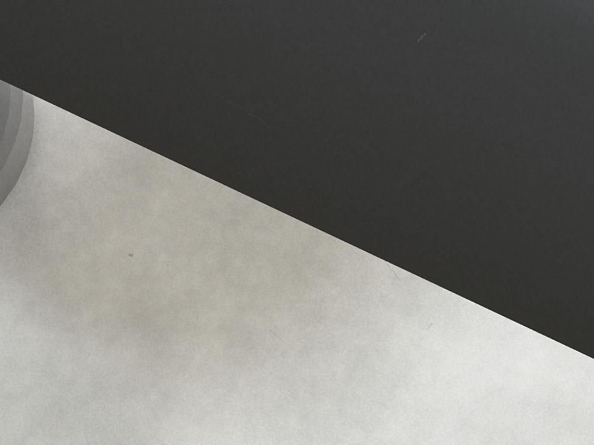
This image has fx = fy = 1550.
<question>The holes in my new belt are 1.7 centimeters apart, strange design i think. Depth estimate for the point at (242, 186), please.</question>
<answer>roughly 25 centimeters</answer>
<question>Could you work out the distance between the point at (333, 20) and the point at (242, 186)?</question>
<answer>roughly 3.6 centimeters</answer>
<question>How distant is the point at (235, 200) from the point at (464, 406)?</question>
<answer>roughly 12 centimeters</answer>
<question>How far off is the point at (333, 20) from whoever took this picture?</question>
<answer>roughly 22.8 centimeters</answer>
